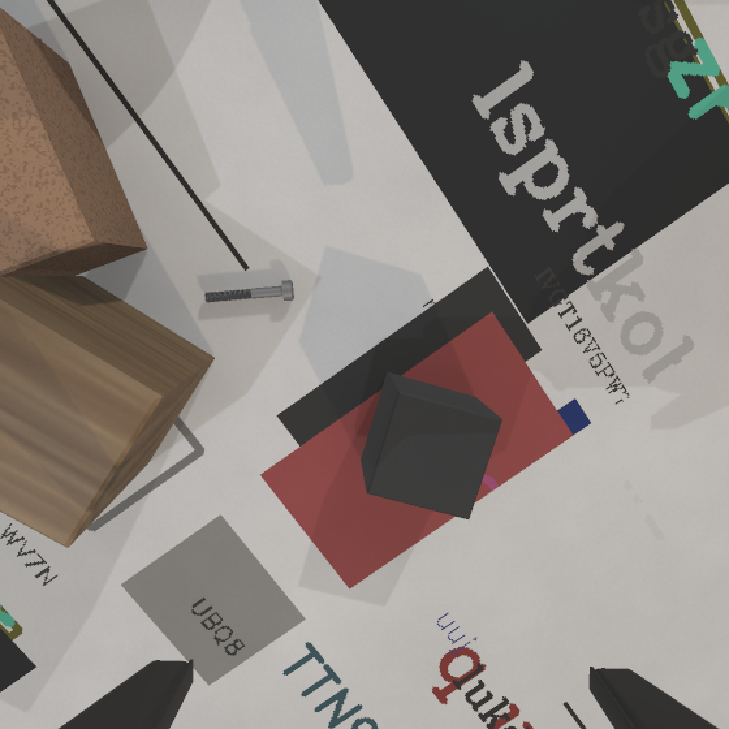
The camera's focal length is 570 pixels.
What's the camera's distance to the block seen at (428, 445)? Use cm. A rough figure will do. 14
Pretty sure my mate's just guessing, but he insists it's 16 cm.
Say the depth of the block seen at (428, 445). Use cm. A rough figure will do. 14
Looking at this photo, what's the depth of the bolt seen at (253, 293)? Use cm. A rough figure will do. 16
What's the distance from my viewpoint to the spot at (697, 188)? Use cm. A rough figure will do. 17
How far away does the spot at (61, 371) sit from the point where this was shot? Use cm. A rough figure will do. 11
